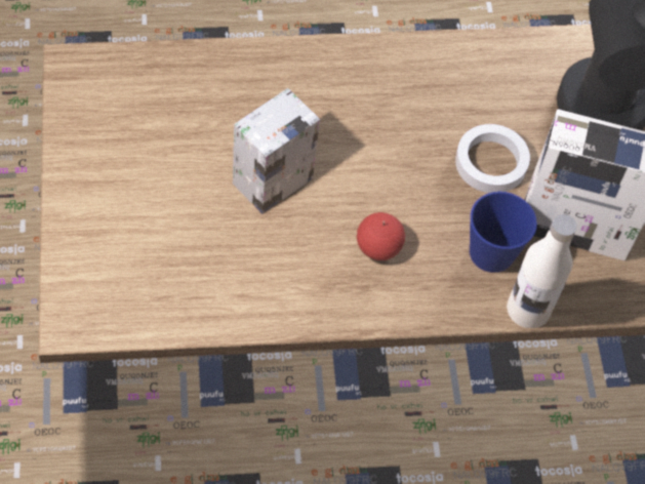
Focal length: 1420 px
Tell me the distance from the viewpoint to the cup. 2 metres
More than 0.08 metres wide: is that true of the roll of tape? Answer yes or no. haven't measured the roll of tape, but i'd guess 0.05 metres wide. yes
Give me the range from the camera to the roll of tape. 2.09 metres
